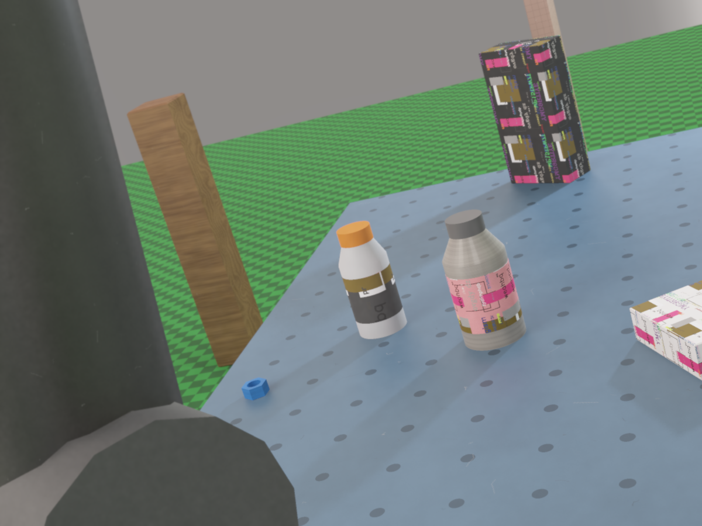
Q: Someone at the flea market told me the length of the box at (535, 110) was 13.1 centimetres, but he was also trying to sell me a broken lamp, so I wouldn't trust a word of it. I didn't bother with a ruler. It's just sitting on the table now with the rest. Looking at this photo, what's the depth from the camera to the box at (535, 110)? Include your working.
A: Physical span ≈ 16.4 cm
Edges: (518, 41), (551, 182)
Span in the image = √((551 − 518)² + (182 − 41)²) = 145 px
Focal length ≈ 1070 px
Distance = focal length × physical span ÷ span in the image = 1070 × 16.4 ÷ 145 = 121.0 cm
